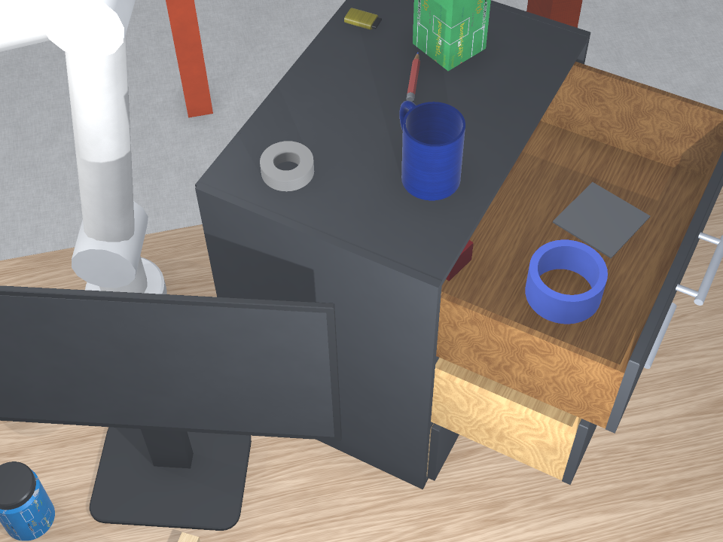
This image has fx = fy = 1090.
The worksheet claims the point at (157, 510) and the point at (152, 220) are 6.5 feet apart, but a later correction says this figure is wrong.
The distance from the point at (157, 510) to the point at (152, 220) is 5.2 feet.
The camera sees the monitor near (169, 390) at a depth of 4.6 feet.
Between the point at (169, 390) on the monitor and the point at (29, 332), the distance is 0.6 feet.
